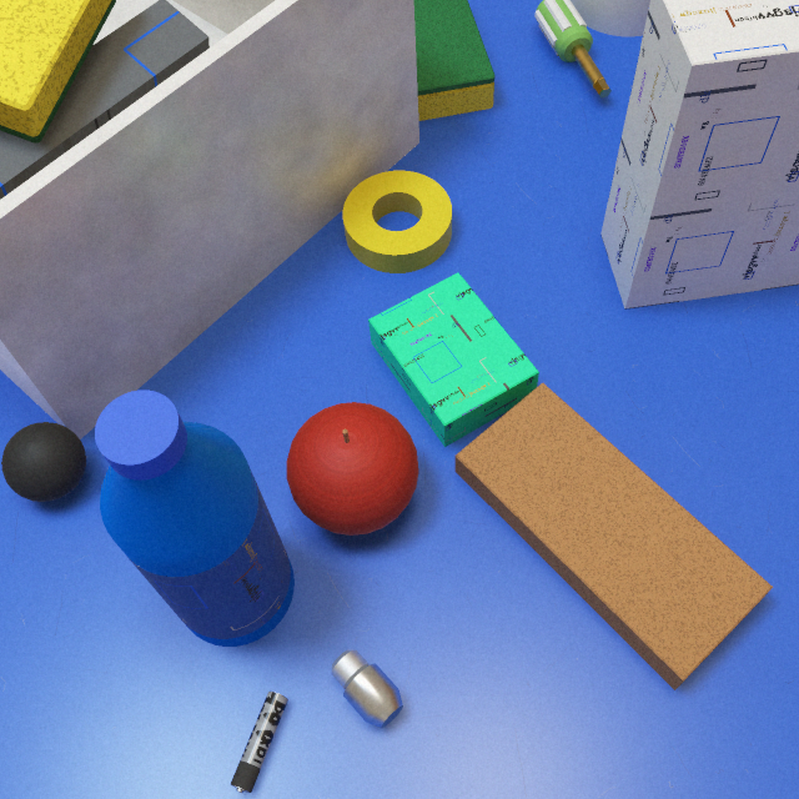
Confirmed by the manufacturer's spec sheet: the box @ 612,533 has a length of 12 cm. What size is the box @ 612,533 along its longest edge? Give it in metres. 0.12 metres.
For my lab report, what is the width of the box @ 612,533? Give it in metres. 0.054 metres.
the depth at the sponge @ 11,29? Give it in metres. 0.398 metres.
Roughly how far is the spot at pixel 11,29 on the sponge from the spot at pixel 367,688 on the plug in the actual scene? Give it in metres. 0.304 metres.
